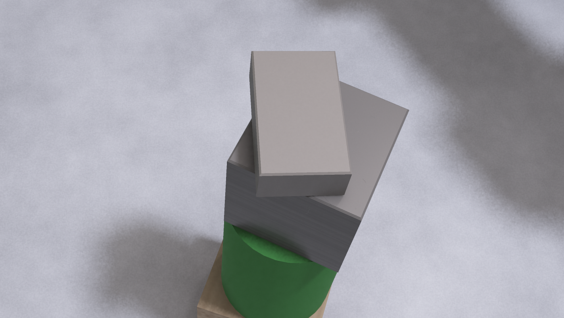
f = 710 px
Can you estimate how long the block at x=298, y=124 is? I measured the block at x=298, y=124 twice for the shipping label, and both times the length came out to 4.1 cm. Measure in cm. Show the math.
Real size ~ 4.1 cm (from the question)
Answer: 4.1 cm
